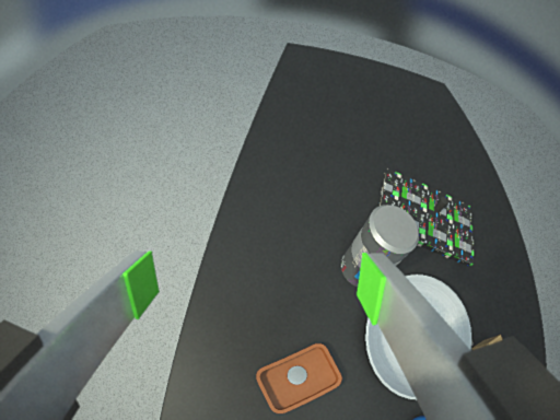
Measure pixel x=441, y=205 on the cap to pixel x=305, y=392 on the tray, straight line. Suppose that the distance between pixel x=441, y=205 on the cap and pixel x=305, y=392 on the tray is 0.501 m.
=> Based on your figure, 0.501 m.
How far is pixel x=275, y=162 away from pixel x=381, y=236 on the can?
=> 0.361 m
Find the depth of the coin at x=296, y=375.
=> The camera is 0.366 m from the coin at x=296, y=375.
